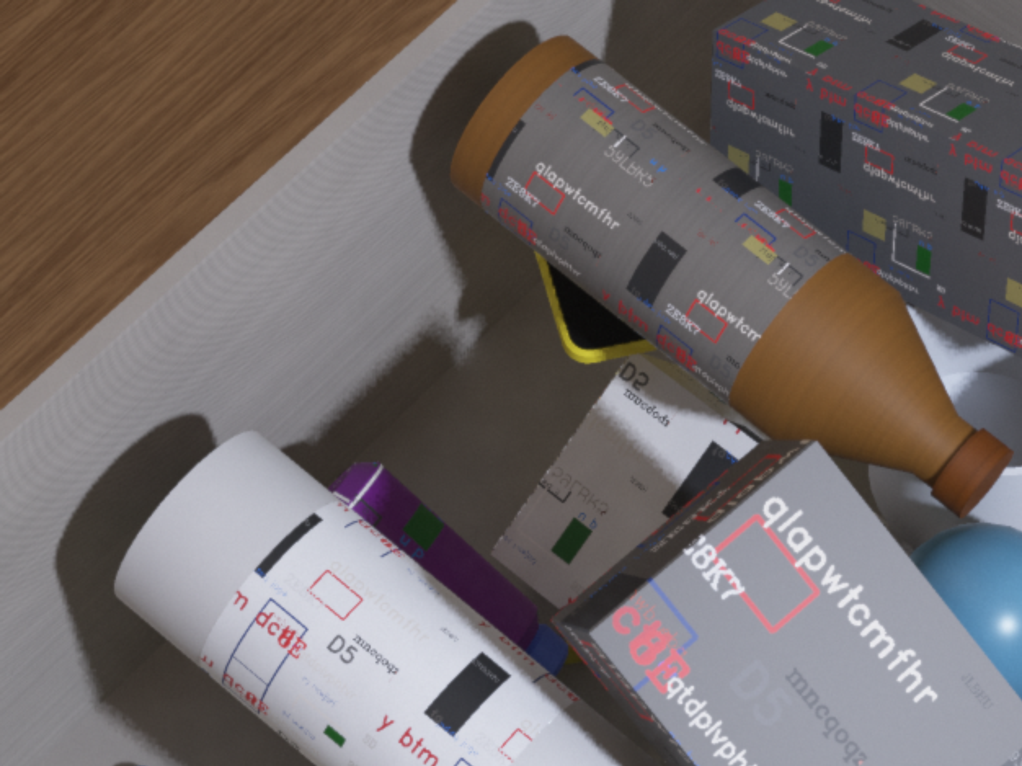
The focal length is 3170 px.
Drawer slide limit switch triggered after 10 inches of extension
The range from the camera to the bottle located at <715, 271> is 43.2 inches.
